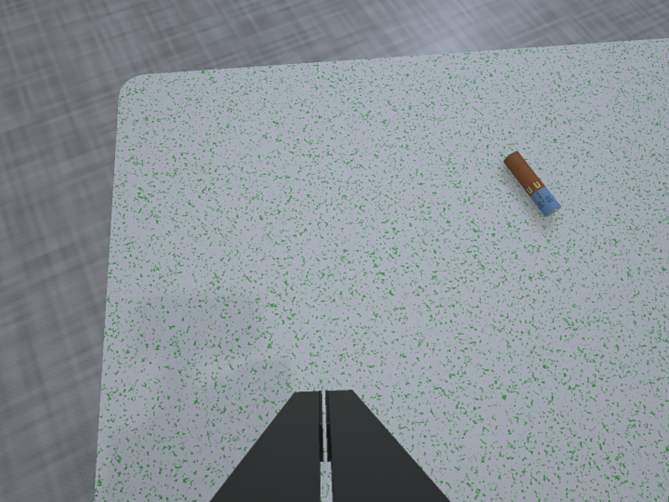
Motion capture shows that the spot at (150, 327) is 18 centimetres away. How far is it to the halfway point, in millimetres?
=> 90
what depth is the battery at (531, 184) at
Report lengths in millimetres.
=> 205
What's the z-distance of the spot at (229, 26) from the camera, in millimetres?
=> 245
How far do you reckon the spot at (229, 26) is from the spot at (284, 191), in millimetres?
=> 111
